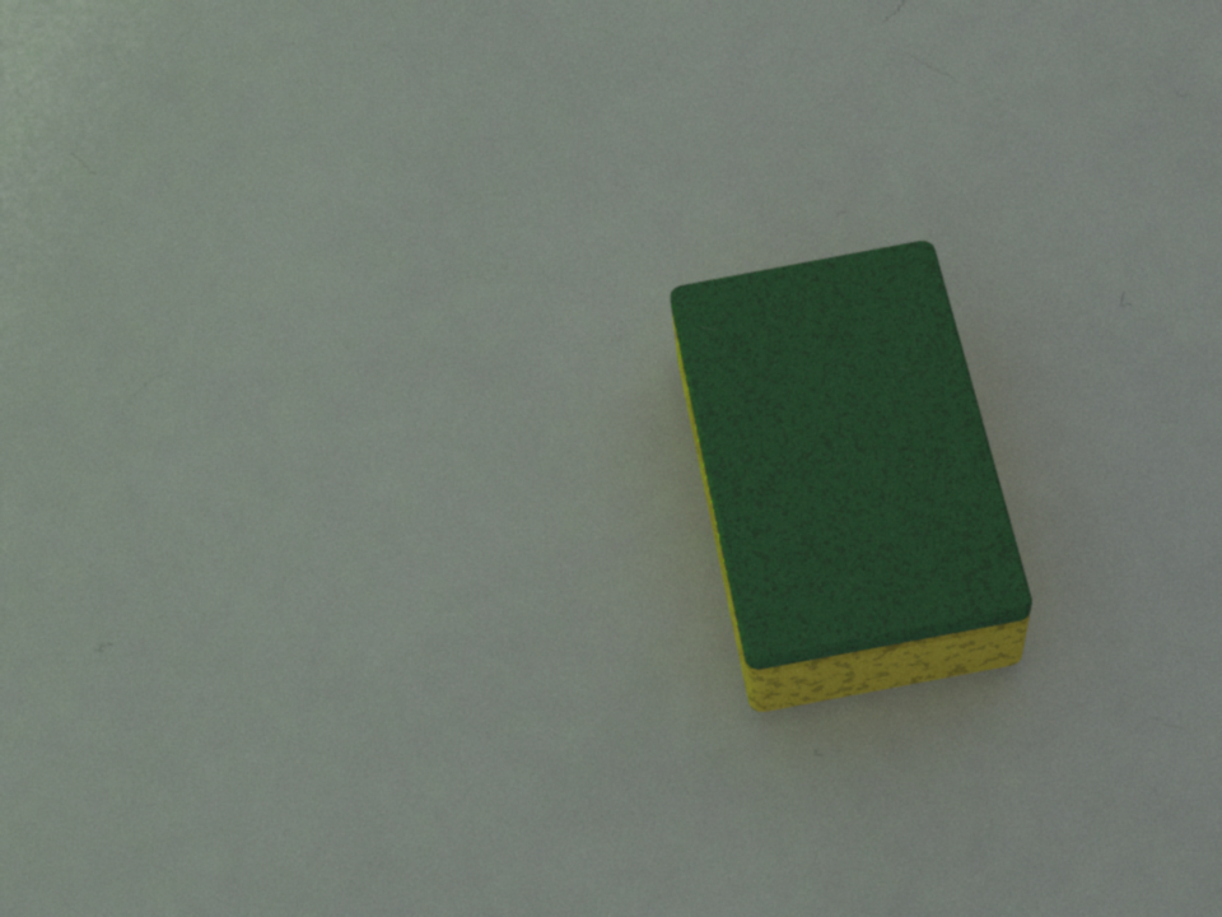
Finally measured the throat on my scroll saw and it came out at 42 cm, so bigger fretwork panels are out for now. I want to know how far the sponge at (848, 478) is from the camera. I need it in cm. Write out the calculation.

Physical size ≈ 6.6 cm
Edge pixels: (708, 504), (990, 445)
Size in the image = √((990 - 708)² + (504 - 445)²) = 288 px
Focal length ≈ 2290 px
Depth = focal length × physical size / size in the image = 2290 × 6.6 / 288 = 52.5 cm
